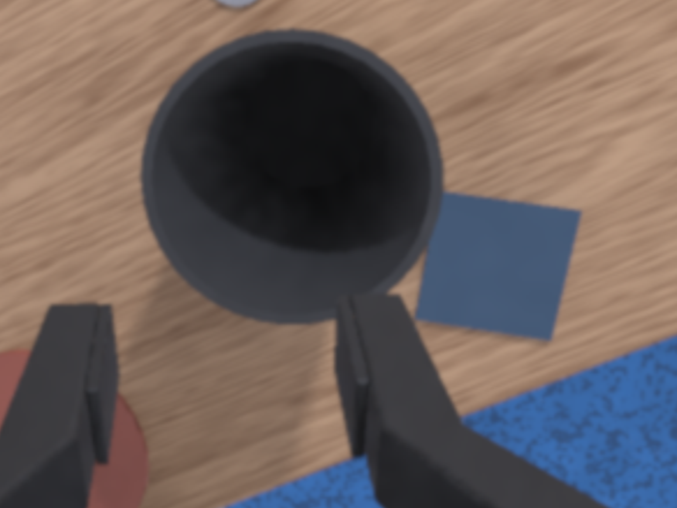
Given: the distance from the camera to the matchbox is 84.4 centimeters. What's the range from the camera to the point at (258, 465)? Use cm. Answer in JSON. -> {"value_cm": 35.8}
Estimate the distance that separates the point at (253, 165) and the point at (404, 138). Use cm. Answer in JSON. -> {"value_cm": 8.2}
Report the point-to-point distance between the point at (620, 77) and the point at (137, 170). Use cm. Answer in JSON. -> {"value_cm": 17.5}
